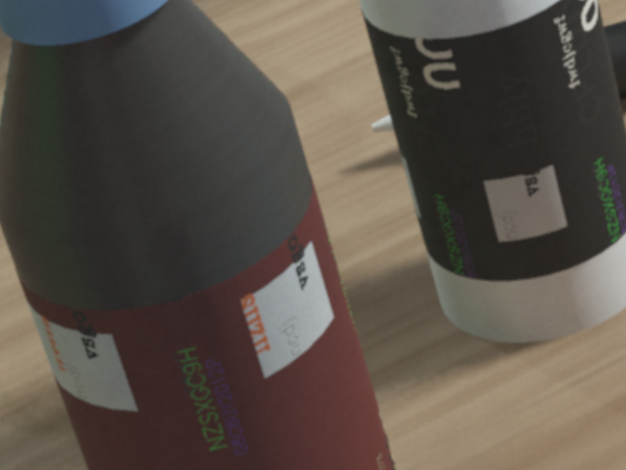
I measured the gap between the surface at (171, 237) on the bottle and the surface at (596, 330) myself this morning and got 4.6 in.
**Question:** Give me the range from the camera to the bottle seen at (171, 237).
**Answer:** 14.4 in

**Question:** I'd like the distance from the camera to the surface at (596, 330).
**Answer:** 18.2 in

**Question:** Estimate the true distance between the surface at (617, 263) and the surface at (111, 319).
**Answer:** 4.6 in

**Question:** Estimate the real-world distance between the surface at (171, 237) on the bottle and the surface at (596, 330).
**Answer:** 4.6 in

